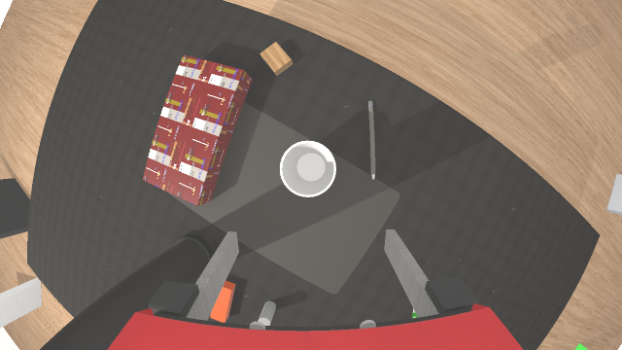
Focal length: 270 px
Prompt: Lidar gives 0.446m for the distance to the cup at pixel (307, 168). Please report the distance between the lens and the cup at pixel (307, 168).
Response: The depth is 0.446m.

